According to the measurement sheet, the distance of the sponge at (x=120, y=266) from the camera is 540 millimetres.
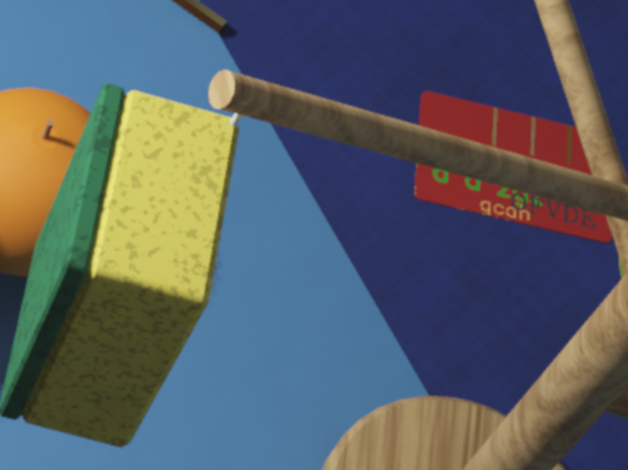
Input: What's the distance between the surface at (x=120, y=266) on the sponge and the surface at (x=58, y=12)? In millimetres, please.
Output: 369
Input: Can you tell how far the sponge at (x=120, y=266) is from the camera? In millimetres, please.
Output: 540
